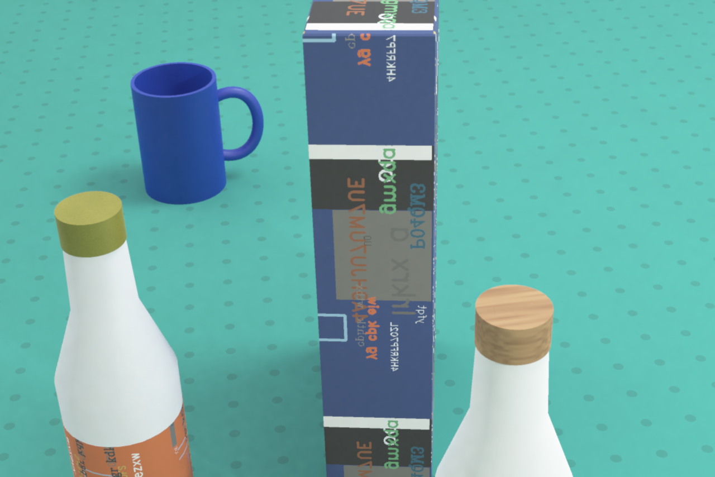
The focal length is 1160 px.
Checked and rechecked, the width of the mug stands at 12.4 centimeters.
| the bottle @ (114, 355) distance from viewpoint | 63.4 centimeters |
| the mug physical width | 12.4 centimeters |
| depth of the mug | 110.9 centimeters |
